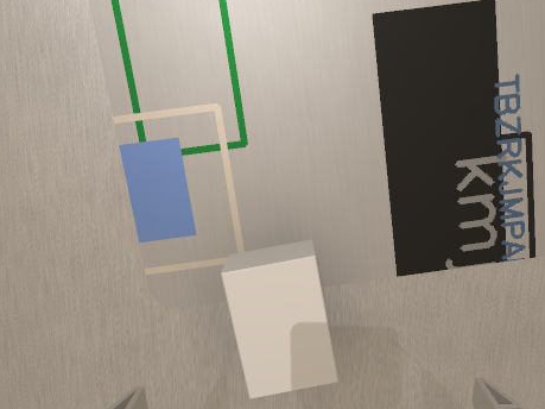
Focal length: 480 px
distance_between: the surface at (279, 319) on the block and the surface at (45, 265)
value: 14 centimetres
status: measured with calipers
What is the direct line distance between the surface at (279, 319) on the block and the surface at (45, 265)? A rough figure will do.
According to the information above, 14 centimetres.
